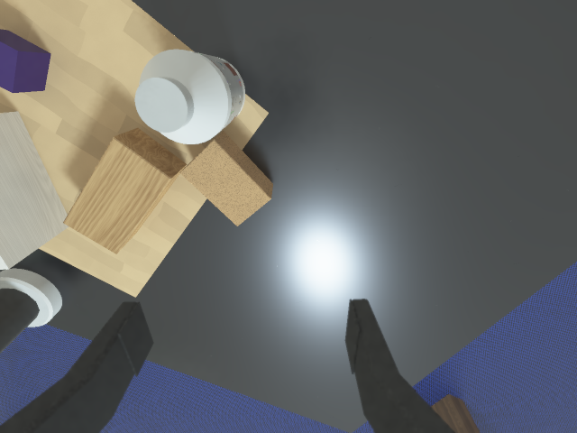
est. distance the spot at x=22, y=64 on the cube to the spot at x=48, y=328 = 201.8 cm
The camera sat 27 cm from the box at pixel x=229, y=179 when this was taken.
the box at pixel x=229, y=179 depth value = 27 cm
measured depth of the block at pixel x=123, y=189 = 27 cm
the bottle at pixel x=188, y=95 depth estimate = 16.6 cm
